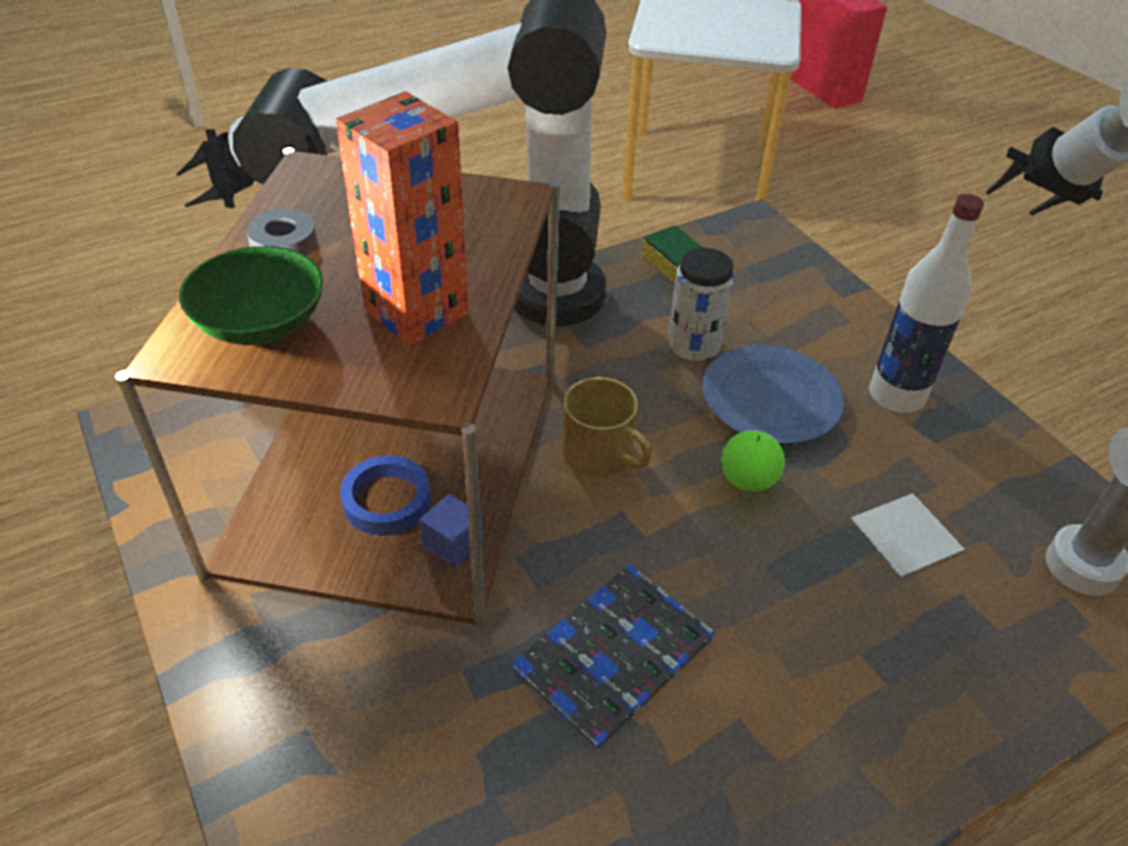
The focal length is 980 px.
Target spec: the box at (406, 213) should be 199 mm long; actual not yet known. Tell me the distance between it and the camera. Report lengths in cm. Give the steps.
Actual span ≈ 21.1 cm
Endpoints: (393, 97), (428, 334)
Span in pixels = √((428 − 393)² + (334 − 97)²) = 240 px
Depth = focal length × actual span / span in pixels = 980 × 21.1 / 240 = 86.2 cm
